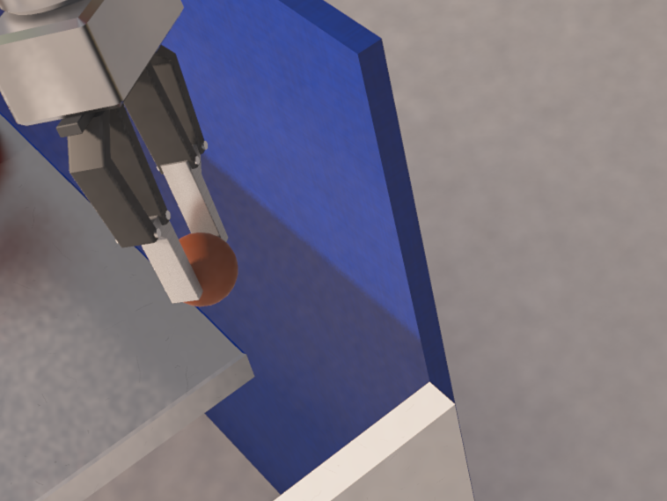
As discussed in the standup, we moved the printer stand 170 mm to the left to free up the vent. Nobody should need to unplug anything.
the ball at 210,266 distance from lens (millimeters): 713
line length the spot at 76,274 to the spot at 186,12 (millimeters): 224
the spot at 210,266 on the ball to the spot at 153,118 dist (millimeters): 82
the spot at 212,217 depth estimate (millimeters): 734
